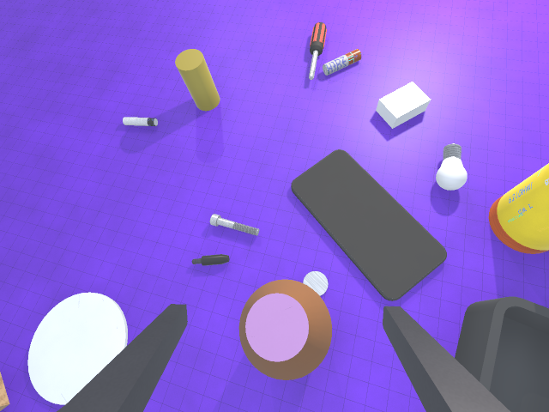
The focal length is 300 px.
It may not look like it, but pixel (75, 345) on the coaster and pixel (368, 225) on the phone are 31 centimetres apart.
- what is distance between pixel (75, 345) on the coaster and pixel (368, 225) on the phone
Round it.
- 31 centimetres
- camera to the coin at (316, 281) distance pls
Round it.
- It's 29 centimetres away.
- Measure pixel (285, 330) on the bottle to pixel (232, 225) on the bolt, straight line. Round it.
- It comes to 19 centimetres.
